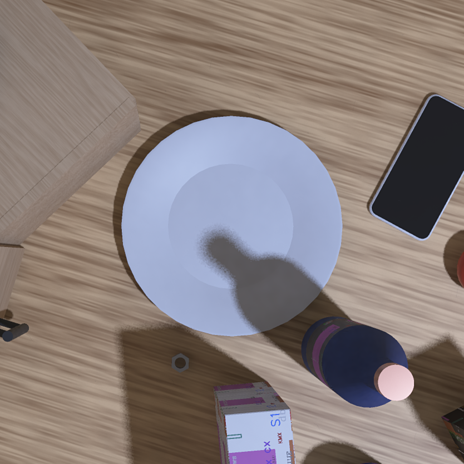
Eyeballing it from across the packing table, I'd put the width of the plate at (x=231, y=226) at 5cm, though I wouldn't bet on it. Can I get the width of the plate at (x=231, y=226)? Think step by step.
Distance ≈ 112.2 cm
Endpoints: (154, 148), (309, 303)
Apparent size = √((309 − 154)² + (303 − 148)²) = 219 px
Focal length ≈ 990 px
Actual size = distance × apparent size ÷ focal length = 112.2 × 219 ÷ 990 = 24.8 cm
